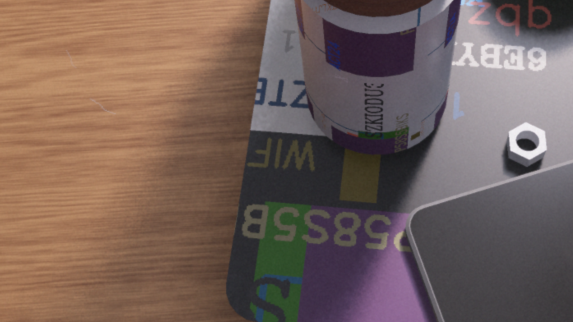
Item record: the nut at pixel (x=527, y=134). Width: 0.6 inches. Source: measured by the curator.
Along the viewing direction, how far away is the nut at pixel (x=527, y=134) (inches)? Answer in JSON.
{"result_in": 14.9}
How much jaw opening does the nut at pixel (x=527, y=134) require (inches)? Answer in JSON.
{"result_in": 0.6}
